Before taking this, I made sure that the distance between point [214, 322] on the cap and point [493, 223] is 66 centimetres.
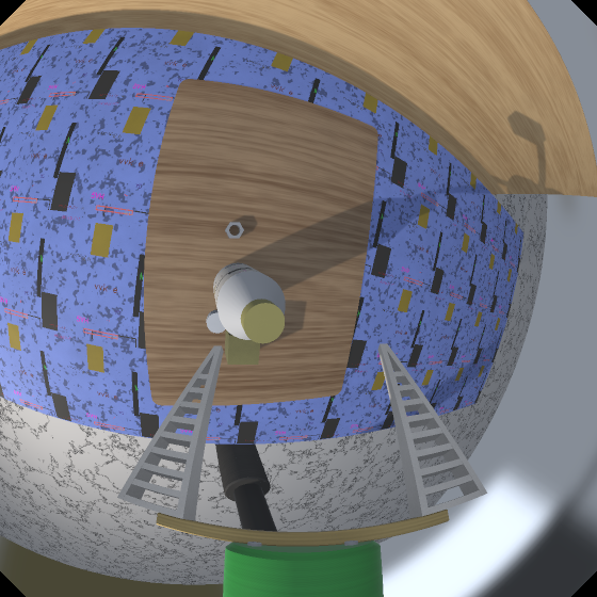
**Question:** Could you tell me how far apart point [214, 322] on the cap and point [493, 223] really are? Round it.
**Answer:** 66 centimetres

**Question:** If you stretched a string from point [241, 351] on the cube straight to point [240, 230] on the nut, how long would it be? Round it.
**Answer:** 14 centimetres

